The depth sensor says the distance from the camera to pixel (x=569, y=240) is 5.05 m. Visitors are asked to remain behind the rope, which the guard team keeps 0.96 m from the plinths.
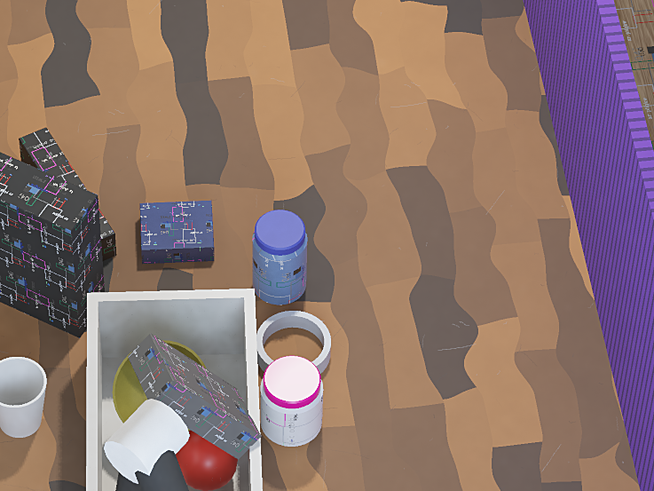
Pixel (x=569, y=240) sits 5.05 m from the camera.
